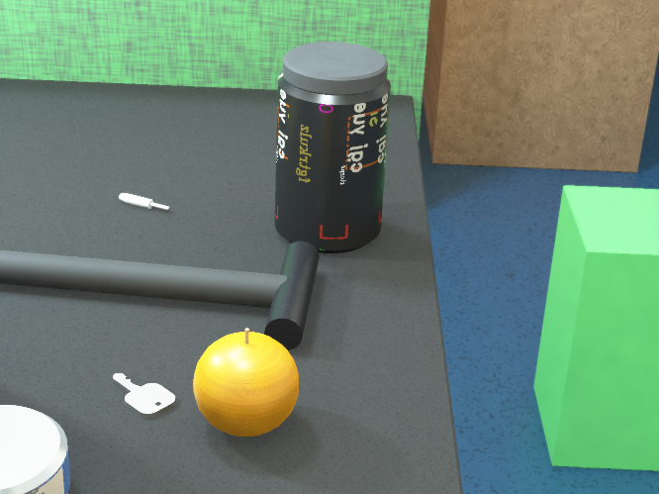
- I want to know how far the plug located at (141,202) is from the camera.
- Looks like 100.5cm.
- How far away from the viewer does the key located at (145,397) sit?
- 77.4cm from the camera.
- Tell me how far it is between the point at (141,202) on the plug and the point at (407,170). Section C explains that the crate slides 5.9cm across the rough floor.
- 24.9cm
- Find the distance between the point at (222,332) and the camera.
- Maybe 85cm.
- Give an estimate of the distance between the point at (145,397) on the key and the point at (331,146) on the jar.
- Roughly 24.7cm.
